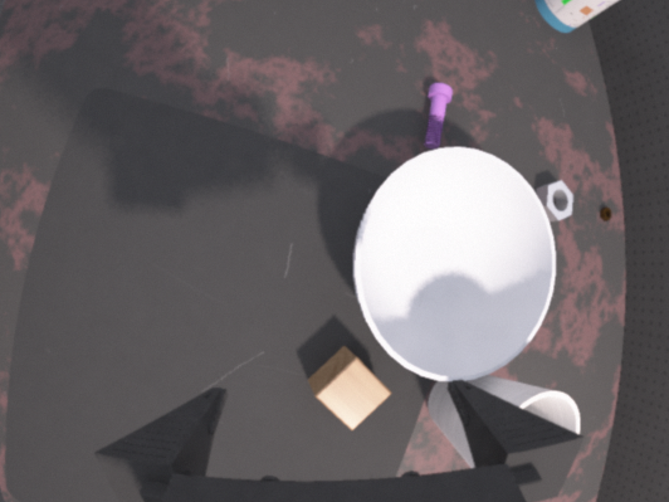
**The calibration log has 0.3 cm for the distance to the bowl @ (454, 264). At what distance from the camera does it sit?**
Roughly 0.297 meters. The 0.3 cm figure must have the wrong number or unit.

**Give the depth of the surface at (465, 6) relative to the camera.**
0.313 meters.

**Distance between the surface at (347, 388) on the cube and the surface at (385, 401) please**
0.06 meters.

